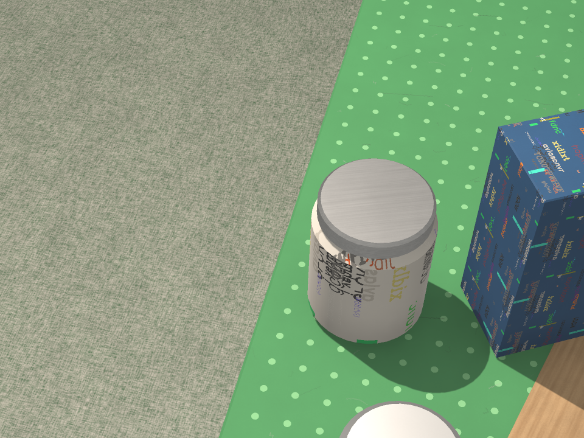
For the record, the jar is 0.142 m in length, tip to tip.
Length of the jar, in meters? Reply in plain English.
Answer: It's 0.142 m long.
